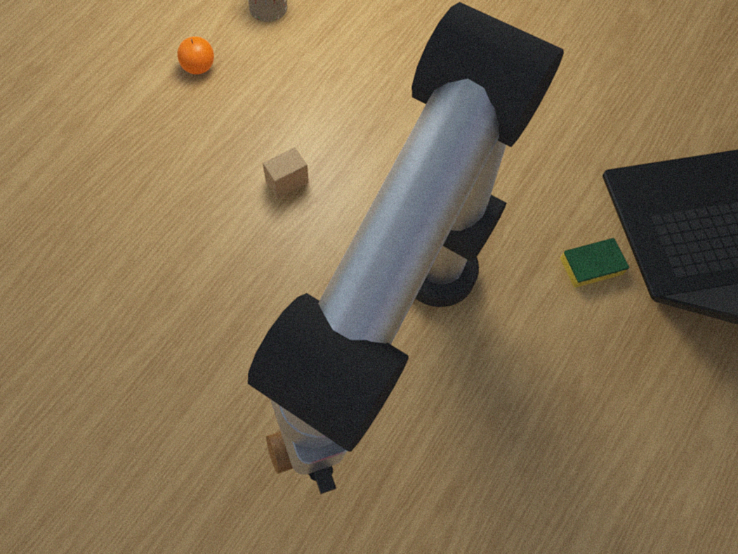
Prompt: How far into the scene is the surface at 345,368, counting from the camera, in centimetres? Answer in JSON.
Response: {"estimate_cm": 50}

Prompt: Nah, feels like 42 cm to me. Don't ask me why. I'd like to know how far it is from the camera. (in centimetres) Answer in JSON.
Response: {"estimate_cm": 50}

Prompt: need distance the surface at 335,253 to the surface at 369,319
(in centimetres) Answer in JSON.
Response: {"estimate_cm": 57}

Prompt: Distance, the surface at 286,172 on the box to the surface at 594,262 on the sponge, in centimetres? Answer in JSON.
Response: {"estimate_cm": 50}

